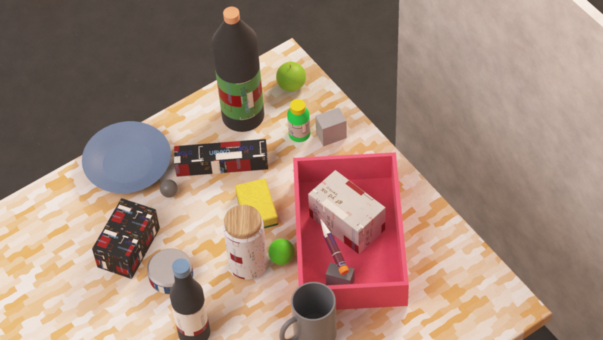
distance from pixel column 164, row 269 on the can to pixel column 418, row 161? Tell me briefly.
Close to 1.09 meters.
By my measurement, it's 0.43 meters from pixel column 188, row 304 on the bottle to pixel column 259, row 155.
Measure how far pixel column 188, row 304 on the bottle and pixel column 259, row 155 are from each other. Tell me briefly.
According to the information above, 0.43 meters.
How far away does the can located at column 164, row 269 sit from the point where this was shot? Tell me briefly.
That's 2.67 meters.
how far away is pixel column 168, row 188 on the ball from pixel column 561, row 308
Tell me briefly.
1.06 meters
